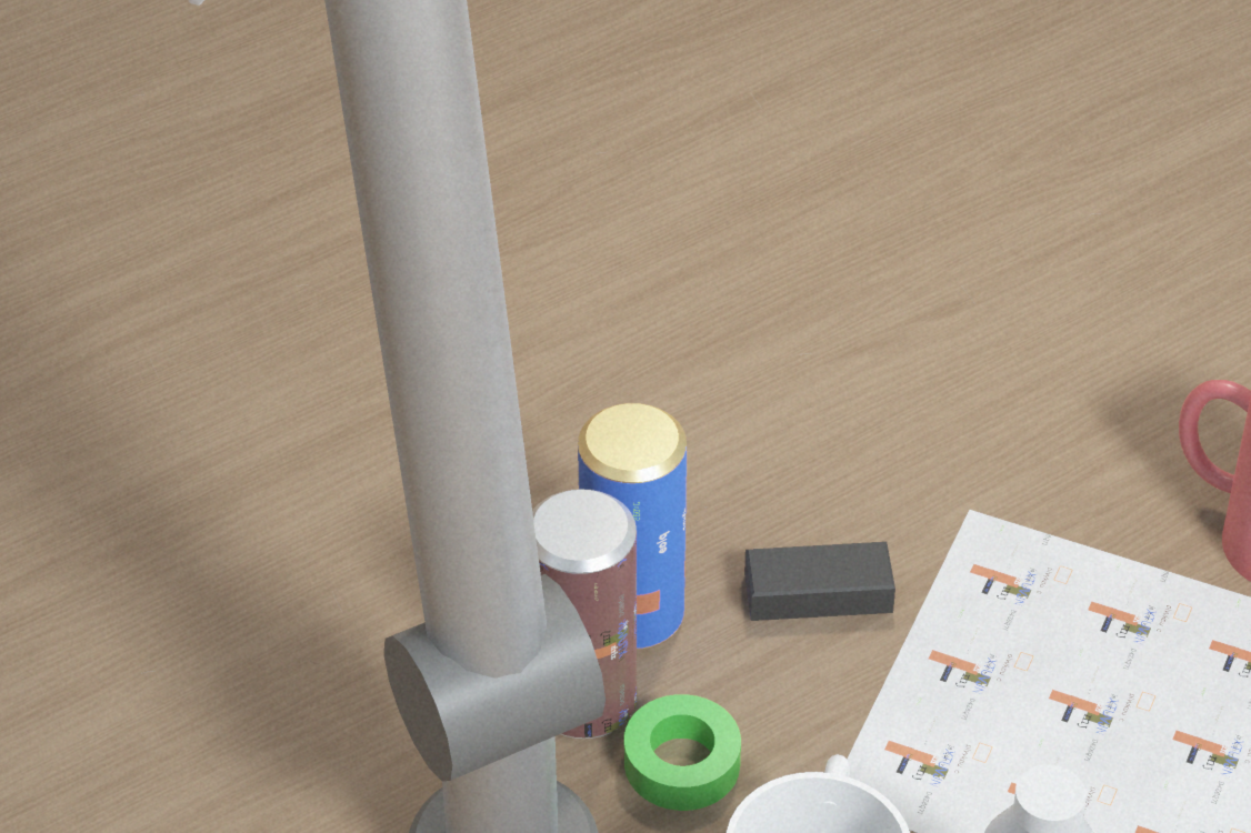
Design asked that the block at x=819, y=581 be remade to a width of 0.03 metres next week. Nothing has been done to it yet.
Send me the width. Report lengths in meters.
~0.04 metres
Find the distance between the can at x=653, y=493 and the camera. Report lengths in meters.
~1.46 metres
